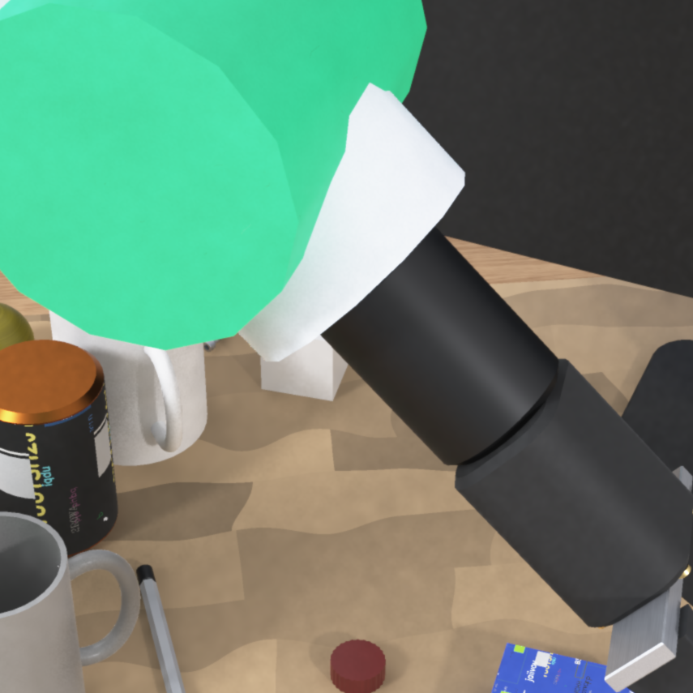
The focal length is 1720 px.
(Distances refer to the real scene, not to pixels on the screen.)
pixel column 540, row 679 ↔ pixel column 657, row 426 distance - 0.243 m.
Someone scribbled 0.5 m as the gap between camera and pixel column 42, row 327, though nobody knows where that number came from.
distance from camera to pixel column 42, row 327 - 1.176 m.
